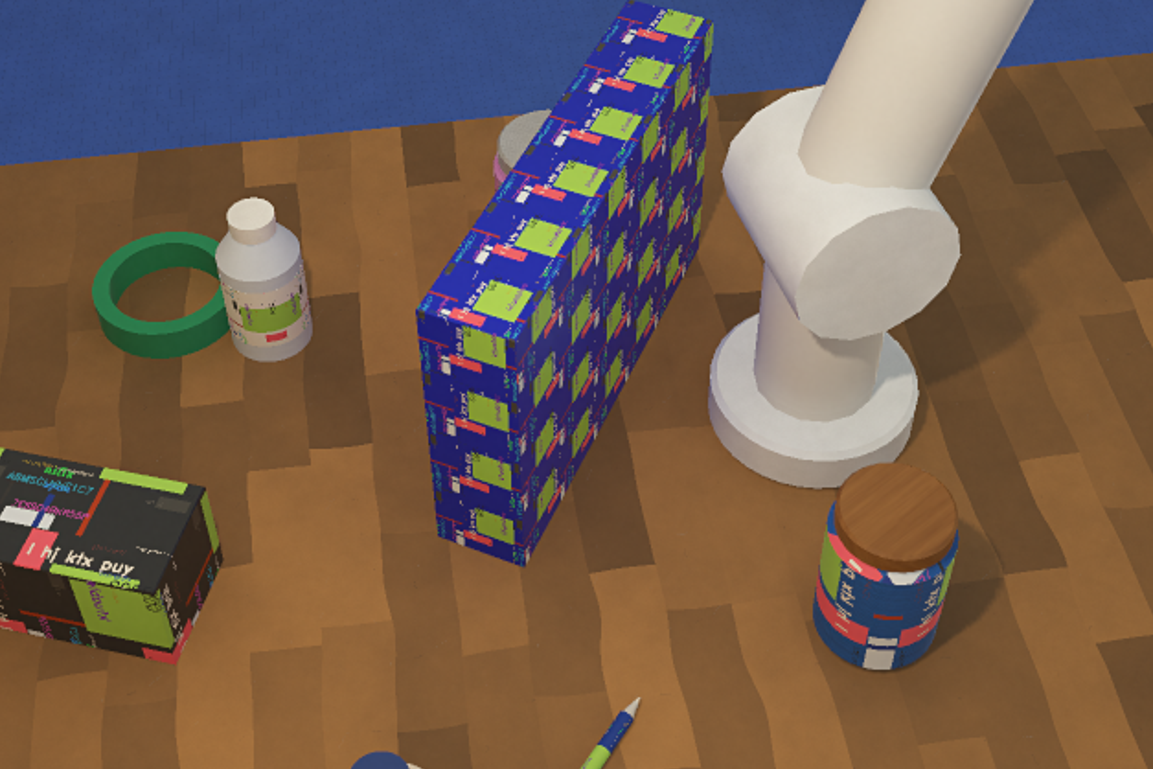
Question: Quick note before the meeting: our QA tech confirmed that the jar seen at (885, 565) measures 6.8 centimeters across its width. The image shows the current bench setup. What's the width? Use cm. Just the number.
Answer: 6.8

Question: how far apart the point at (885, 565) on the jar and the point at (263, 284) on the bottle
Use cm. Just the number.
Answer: 43.5

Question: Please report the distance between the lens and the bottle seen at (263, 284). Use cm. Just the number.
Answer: 110.7

